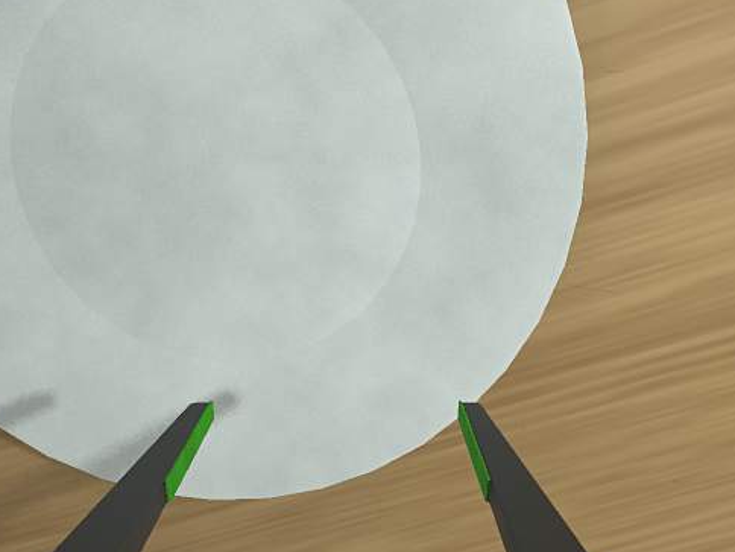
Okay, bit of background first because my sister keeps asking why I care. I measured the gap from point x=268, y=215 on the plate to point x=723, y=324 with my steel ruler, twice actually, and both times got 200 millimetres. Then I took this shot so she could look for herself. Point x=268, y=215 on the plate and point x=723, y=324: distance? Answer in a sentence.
I get 200 millimetres.

